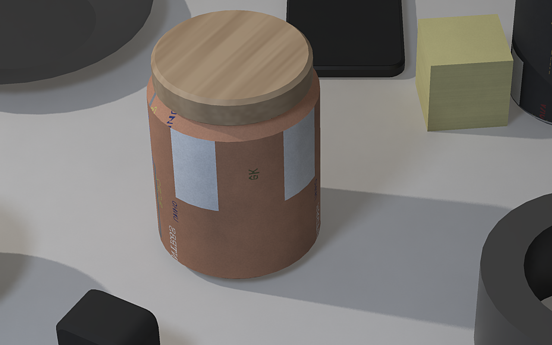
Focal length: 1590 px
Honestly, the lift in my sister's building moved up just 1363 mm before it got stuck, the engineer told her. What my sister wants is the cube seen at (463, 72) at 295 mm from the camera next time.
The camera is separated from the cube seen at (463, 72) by 841 mm.
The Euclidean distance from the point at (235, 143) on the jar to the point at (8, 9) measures 293 mm.
